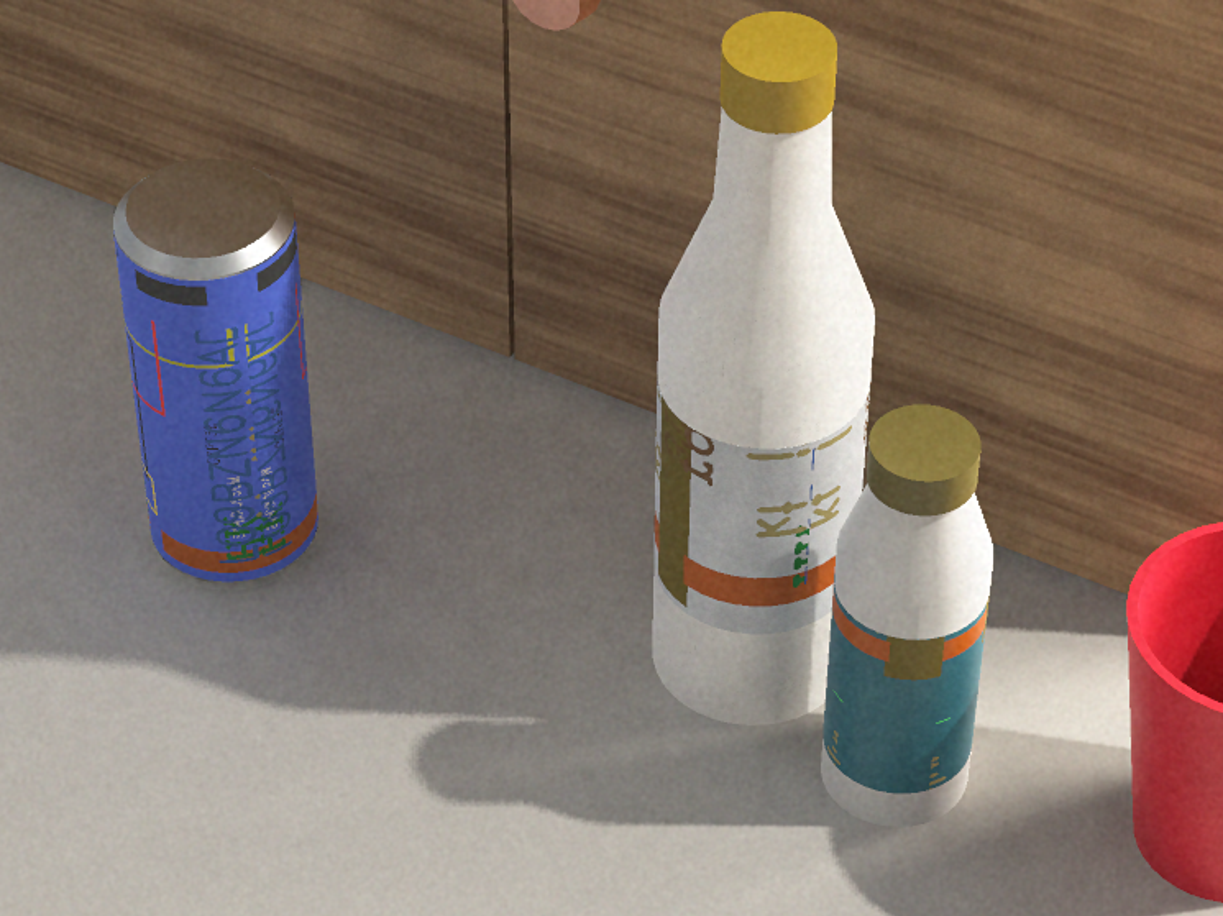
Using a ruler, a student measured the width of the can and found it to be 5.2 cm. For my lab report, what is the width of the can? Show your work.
True size ≈ 5.2 cm (from the question)
There's nothing to calculate: the width is 5.2 cm.
